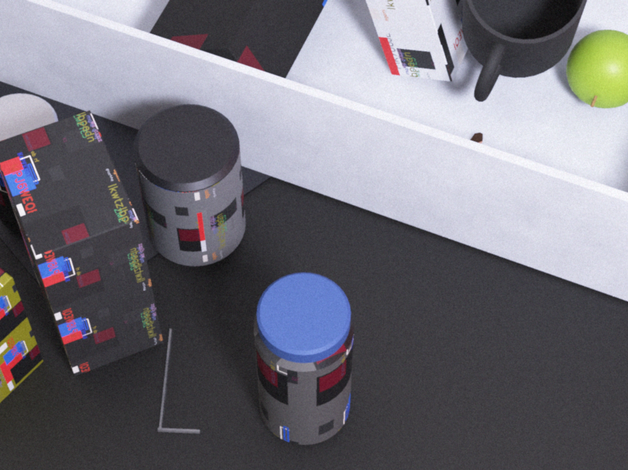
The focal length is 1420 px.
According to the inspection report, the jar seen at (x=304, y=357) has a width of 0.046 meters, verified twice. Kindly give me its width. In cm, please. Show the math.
Actual span = 4.6 cm, as given
Answer: 4.6 cm
